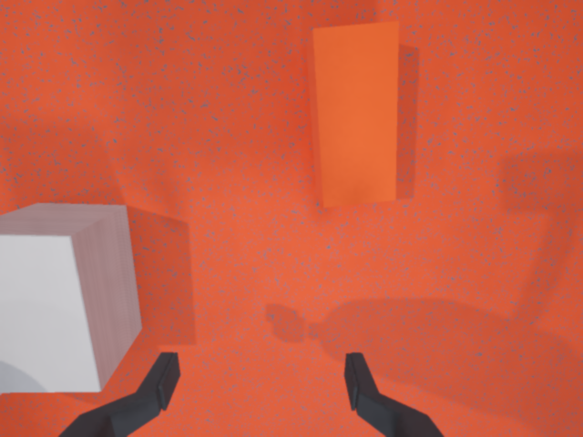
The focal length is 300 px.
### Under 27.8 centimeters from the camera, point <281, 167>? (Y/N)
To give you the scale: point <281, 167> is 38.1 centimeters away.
N

